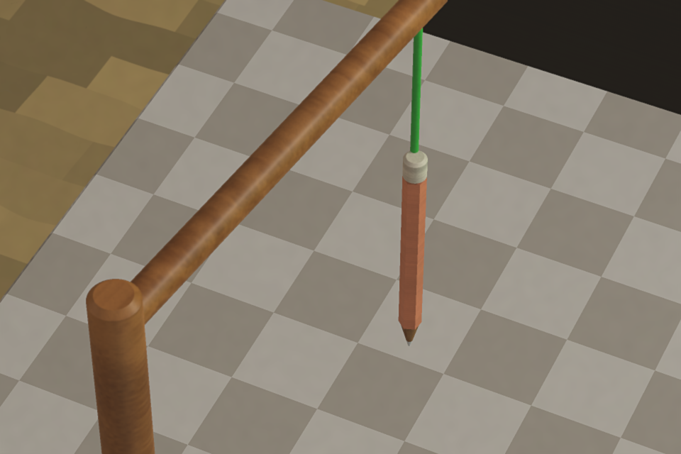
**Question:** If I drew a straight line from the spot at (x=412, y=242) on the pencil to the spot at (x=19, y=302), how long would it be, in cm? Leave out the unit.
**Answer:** 42.4

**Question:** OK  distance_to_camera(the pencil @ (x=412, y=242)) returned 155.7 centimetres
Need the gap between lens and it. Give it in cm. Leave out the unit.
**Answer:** 155.7

